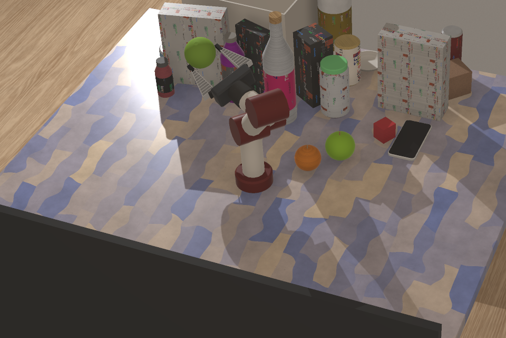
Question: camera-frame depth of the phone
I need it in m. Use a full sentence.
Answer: The distance from the camera to the phone is 2.91m.

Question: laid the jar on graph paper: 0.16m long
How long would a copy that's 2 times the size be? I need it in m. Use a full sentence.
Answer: That would be 0.32m.

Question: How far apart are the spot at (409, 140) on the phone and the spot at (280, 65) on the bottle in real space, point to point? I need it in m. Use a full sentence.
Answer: The vector from the spot at (409, 140) on the phone to the spot at (280, 65) on the bottle has a length of 0.37m.

